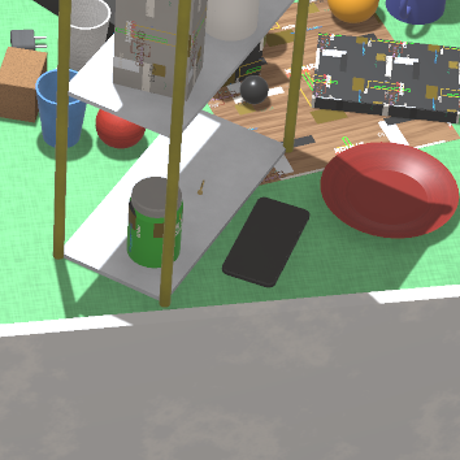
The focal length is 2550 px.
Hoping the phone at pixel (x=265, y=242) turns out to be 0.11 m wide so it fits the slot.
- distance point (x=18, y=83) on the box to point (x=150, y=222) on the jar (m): 0.34
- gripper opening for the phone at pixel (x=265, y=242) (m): 0.07
